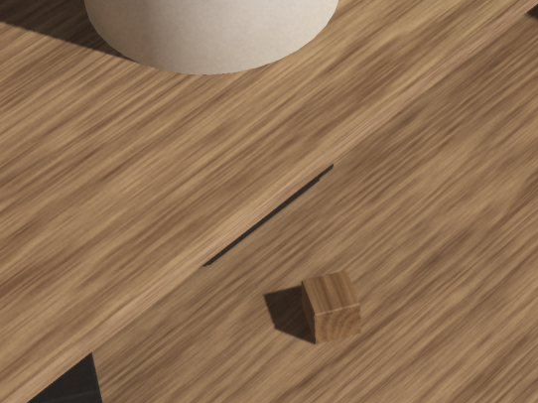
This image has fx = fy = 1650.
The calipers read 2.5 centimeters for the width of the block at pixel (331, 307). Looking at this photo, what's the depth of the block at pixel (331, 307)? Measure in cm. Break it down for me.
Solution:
True size = 2.5 cm (given)
Opposite edges: (305, 313), (358, 300)
Size in the image = sqrt((358 - 305)^2 + (313 - 300)^2) = 55 px
Distance = focal length * true size / size in the image = 1650 * 2.5 / 55 = 75.0 cm
